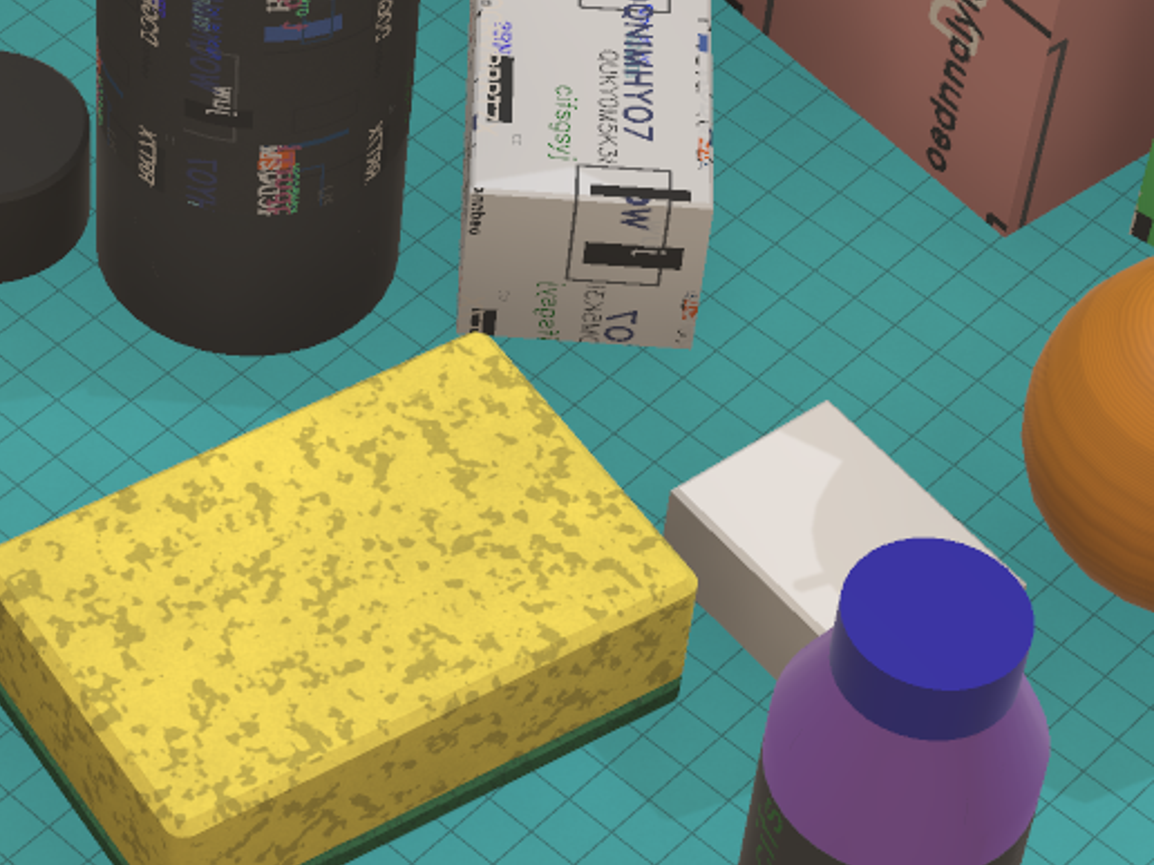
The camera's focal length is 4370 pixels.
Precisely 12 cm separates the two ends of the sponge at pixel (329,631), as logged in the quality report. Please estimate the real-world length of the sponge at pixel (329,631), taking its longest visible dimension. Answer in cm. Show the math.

True size = 12.0 cm (from the question)
So the length is 12.0 cm.
